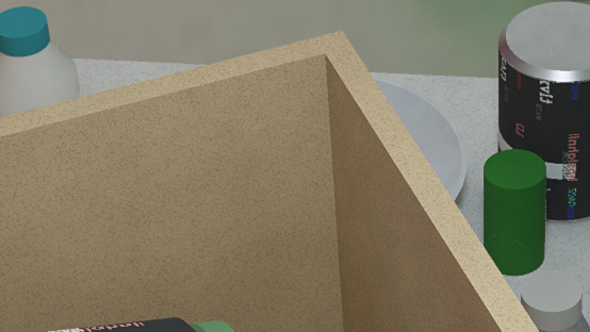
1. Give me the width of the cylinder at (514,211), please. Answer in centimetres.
3.4
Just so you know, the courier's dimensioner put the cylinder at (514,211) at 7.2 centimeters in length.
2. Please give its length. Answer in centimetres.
7.2
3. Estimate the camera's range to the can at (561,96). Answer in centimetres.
115.4
